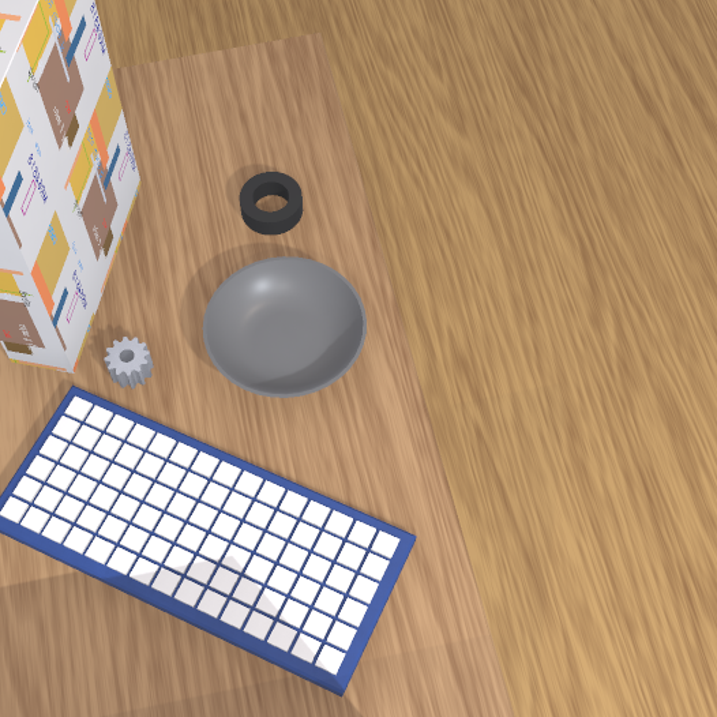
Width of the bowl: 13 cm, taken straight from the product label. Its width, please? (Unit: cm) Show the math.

Actual span = 13.0 cm (your figure)
No estimate is needed, so the answer is 13.0 cm.
